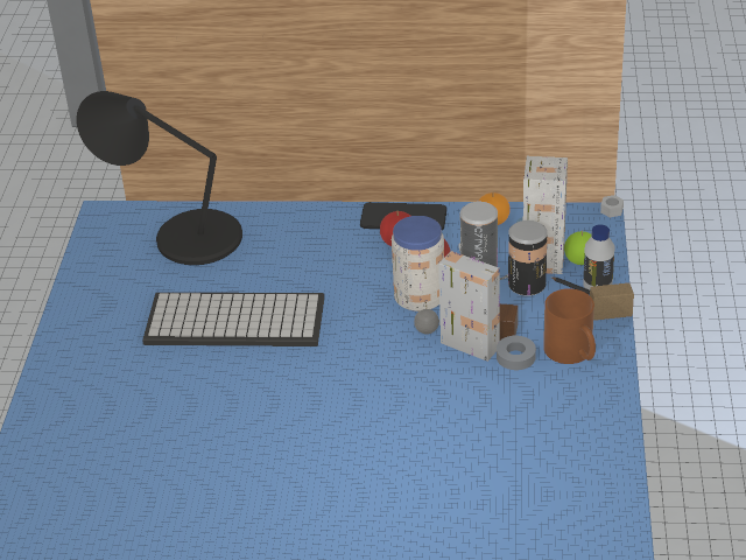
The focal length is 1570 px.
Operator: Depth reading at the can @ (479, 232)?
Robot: approximately 9 feet
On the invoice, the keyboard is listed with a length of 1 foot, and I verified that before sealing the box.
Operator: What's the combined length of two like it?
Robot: 2 feet
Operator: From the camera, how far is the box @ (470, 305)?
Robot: approximately 8.6 feet
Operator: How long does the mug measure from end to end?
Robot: approximately 0.4 feet
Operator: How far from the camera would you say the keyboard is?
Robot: approximately 9.1 feet
